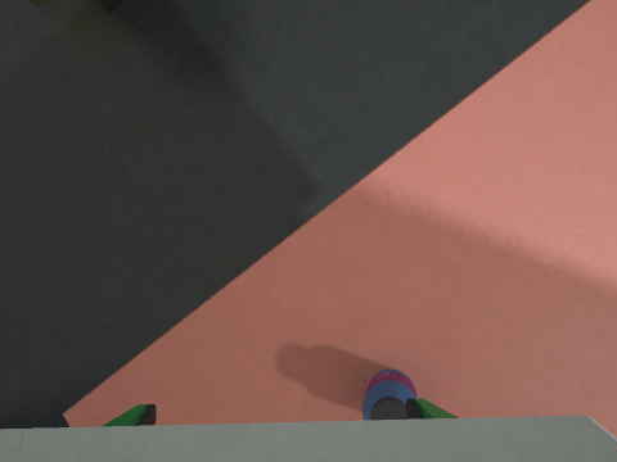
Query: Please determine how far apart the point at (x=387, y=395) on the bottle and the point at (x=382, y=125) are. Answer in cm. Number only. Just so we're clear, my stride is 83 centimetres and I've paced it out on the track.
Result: 102.9
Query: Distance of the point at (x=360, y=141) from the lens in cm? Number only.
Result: 131.1
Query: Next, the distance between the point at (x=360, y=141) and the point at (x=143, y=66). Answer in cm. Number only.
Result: 71.5
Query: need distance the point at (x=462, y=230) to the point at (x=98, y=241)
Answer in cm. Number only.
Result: 123.5
